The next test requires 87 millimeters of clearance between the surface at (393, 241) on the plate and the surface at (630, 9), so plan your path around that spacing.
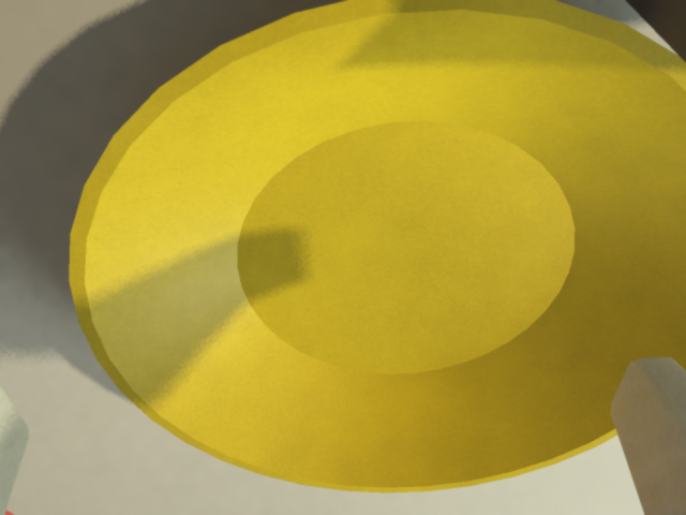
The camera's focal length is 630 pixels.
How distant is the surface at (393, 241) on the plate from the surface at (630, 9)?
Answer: About 65 millimeters
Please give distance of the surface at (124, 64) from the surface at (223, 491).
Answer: About 161 millimeters
